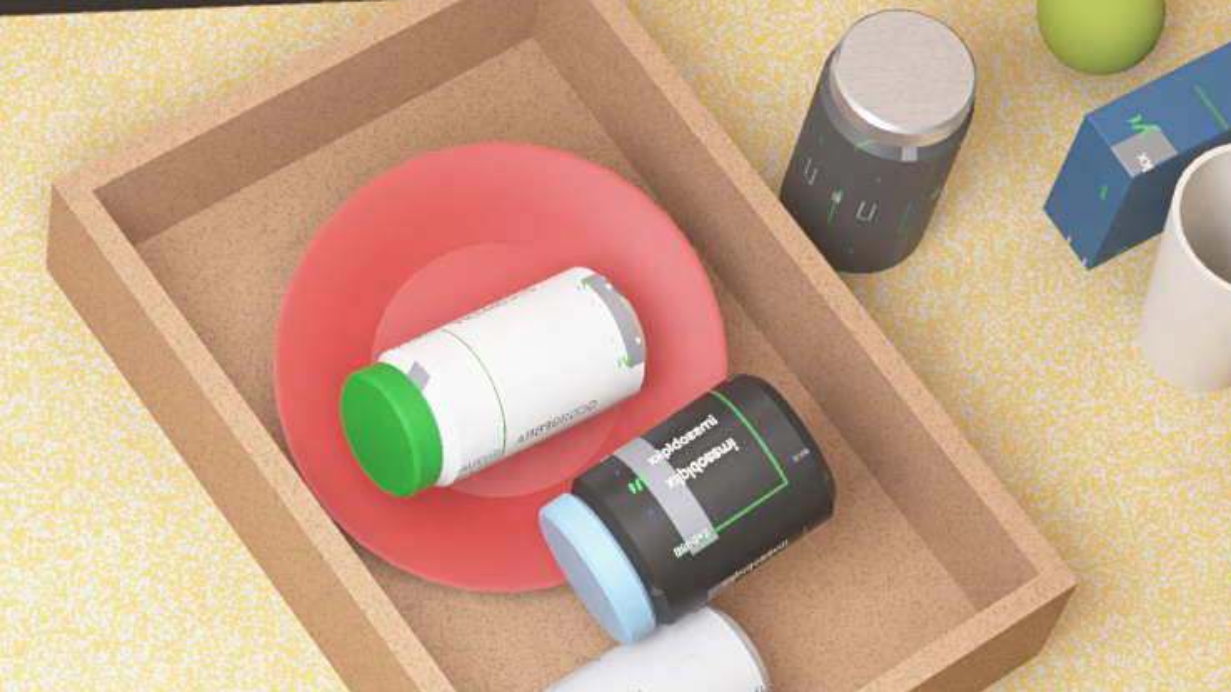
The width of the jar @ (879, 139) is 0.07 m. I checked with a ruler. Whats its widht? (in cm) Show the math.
True size = 7.0 cm (your figure)
No estimate is needed, so the answer is 7.0 cm.
